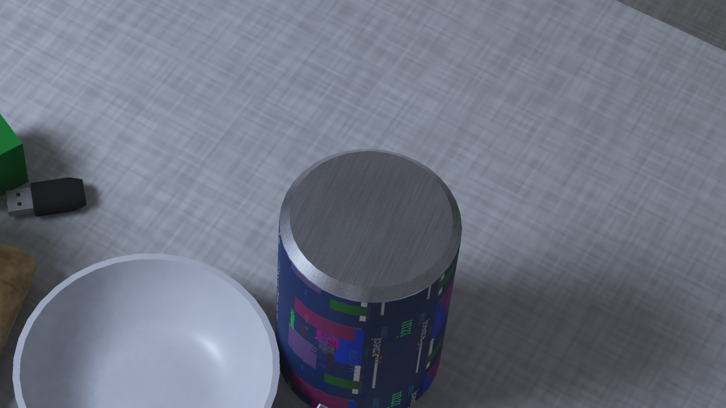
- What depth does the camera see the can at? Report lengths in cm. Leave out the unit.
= 76.4
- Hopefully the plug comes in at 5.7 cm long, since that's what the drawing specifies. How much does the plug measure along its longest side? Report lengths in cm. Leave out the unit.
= 3.6
